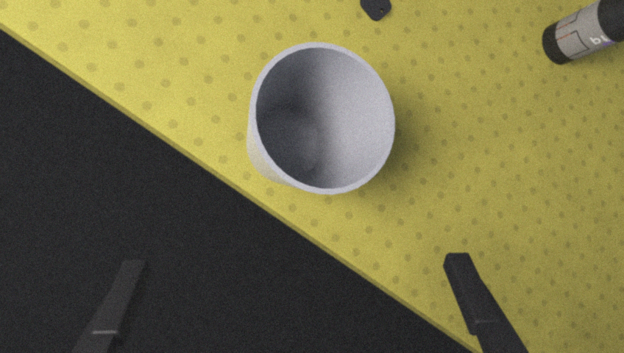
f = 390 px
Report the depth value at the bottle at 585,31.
348 millimetres
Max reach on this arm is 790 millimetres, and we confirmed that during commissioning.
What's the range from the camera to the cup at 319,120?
287 millimetres
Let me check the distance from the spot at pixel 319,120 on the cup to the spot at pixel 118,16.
153 millimetres
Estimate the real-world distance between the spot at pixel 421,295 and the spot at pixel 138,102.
257 millimetres
